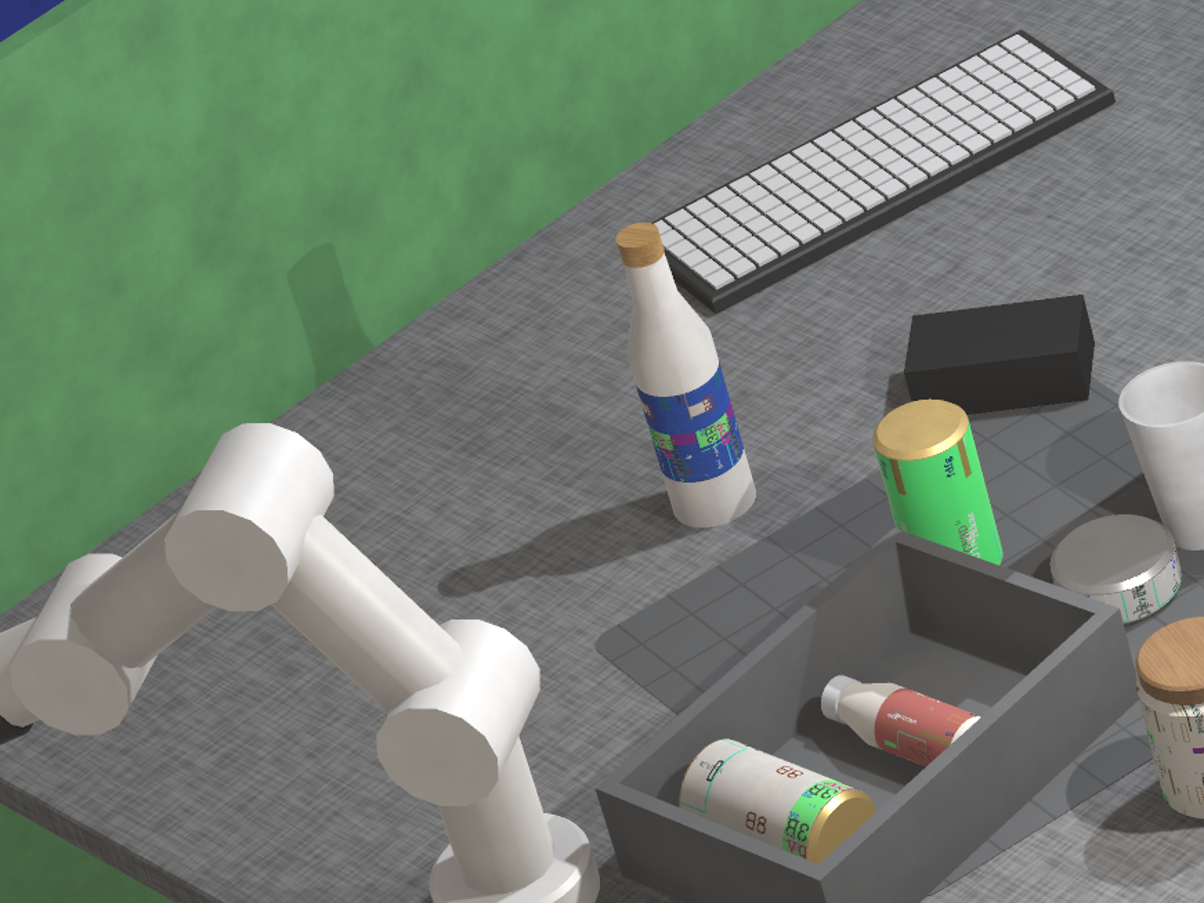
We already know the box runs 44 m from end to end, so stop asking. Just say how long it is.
Roughly 0.14 m. The 44 m figure must have the wrong number or unit.

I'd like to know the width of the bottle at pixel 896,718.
0.04 m

